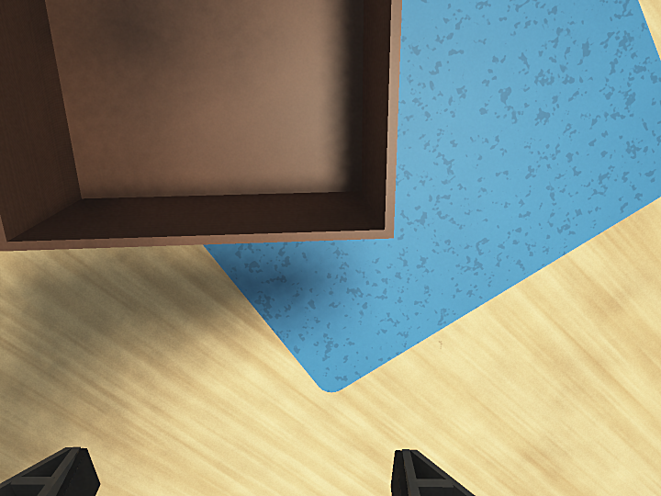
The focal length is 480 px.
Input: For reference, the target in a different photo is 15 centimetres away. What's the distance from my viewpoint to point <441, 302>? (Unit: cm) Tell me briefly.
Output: 25.3 cm or so.
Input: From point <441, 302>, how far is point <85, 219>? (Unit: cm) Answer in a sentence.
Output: They're about 17.1 cm apart.
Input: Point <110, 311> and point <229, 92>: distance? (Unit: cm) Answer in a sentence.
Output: They're about 12.5 cm apart.
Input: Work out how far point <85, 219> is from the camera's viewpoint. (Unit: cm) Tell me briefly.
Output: Maybe 18.6 cm.
